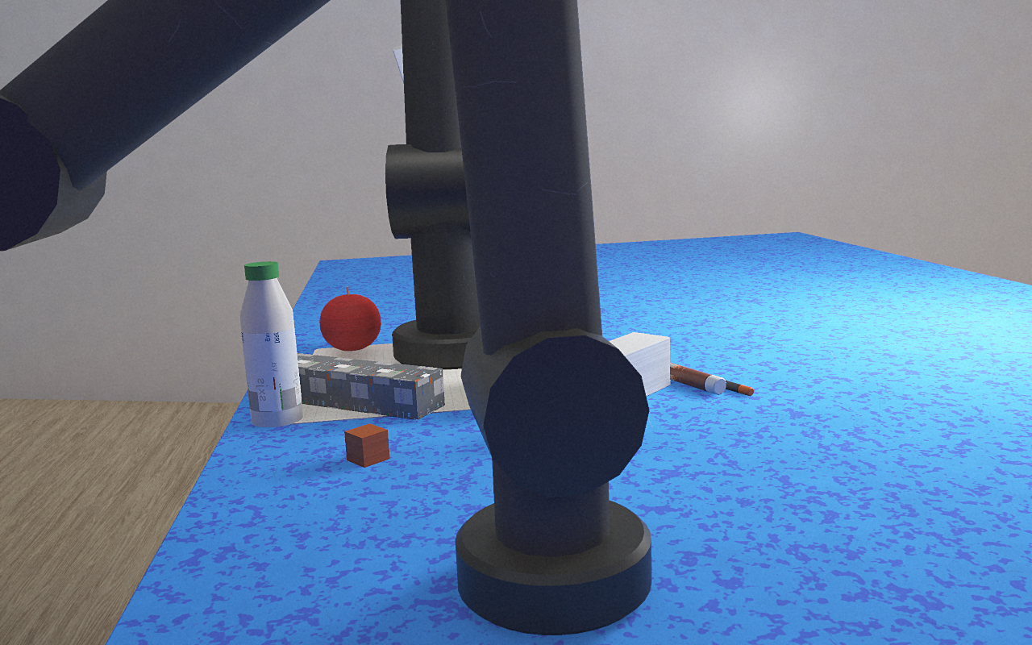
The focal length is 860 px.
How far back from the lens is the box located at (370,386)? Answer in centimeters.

82.4 cm

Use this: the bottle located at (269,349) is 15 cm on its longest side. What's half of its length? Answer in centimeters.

7.5 cm

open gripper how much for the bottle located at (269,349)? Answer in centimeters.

4.6 cm

